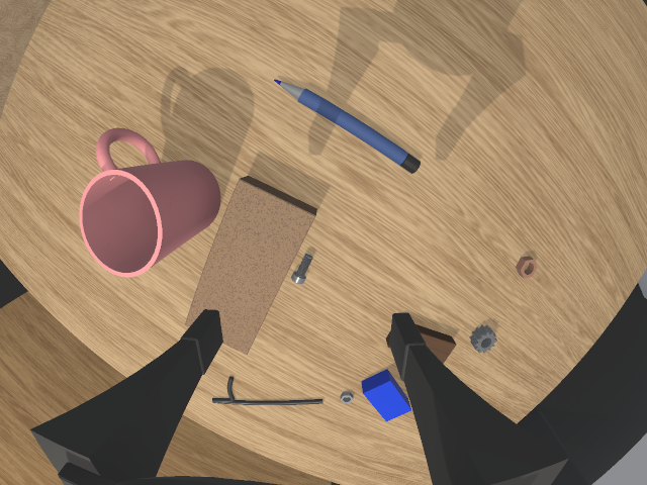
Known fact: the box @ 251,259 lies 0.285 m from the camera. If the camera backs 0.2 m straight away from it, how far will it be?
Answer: It works out to 0.485 m.
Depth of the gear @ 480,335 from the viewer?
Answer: 0.332 m from the camera.
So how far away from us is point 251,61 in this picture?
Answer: The camera is 0.264 m from point 251,61.
